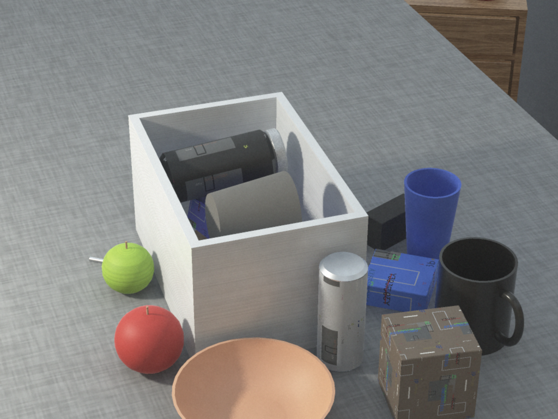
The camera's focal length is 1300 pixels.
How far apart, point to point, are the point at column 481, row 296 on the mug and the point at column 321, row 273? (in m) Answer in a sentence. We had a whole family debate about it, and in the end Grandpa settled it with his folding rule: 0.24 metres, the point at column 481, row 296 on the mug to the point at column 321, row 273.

The distance from the point at column 481, row 296 on the mug to the point at column 321, row 273 is 0.24 metres.

